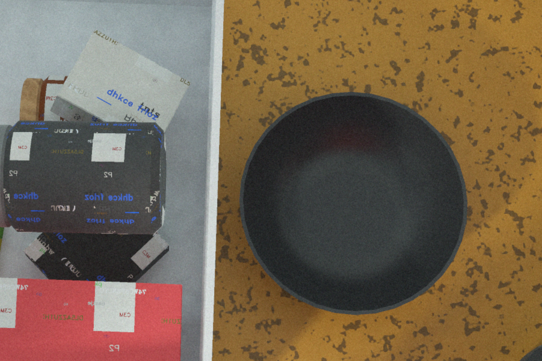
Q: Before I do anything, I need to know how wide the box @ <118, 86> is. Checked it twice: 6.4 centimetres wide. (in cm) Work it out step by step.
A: Real size = 6.4 cm (your figure)
There's nothing to calculate: the width is 6.4 cm.
